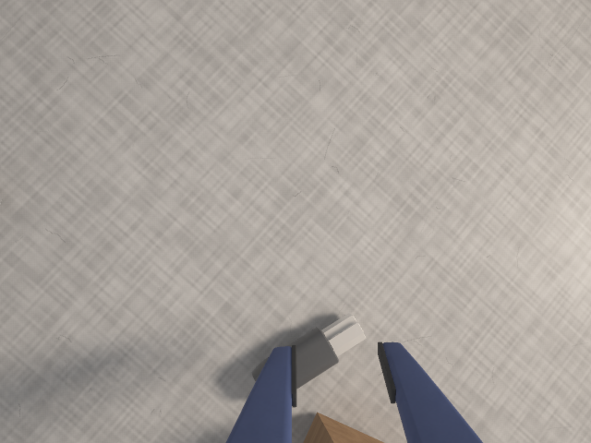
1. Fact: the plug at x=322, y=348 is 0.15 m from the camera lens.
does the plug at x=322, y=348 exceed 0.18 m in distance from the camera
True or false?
False
